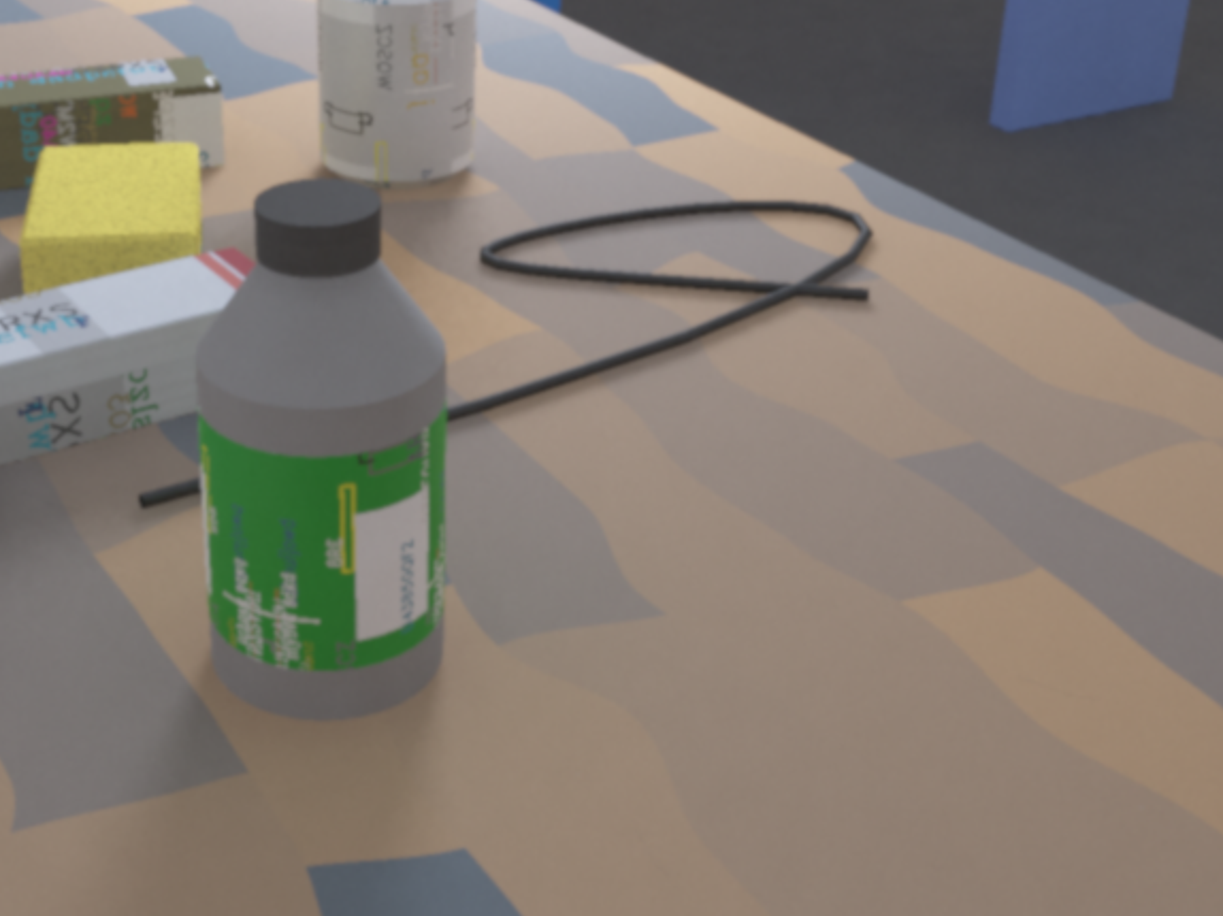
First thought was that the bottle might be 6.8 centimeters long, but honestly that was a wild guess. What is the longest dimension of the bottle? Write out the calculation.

Depth: about 45.1 cm
Edge pixels: (320, 180), (320, 718)
Apparent size = 718 - 180 = 538 px
Focal length: about 1860 px
Actual size = depth * apparent size / focal length = 45.1 * 538 / 1860 = 13.0 cm
